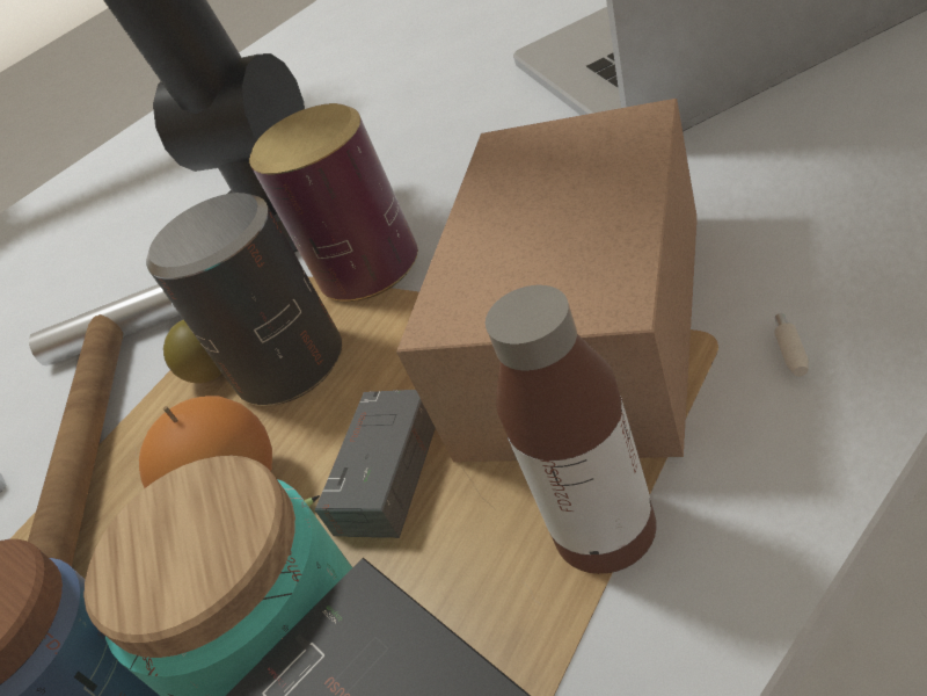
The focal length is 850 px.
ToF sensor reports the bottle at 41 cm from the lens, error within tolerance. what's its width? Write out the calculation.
Distance from the camera = 41.0 cm, as given
Edge pixels: (512, 446), (624, 412)
Span in pixels = sqrt((624 - 512)**2 + (446 - 412)**2) = 117 px
Real span = distance from the camera * span in pixels / focal length = 41.0 * 117 / 850 = 5.6 cm
